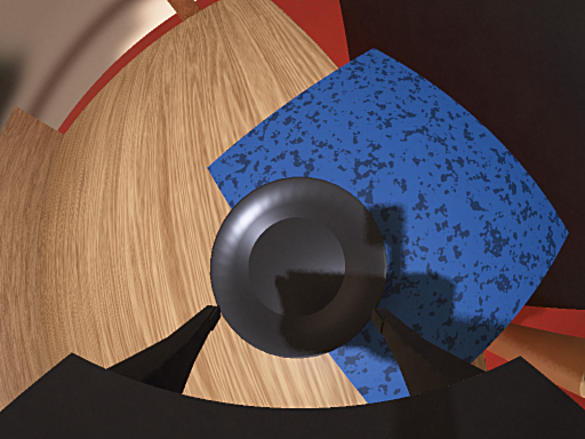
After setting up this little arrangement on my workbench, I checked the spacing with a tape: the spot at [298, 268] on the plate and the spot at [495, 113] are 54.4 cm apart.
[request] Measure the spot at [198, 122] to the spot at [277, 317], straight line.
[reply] Around 35.3 cm.
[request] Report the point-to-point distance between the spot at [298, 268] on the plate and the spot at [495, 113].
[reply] 54.4 cm.
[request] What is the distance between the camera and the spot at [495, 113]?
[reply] Around 35.4 cm.
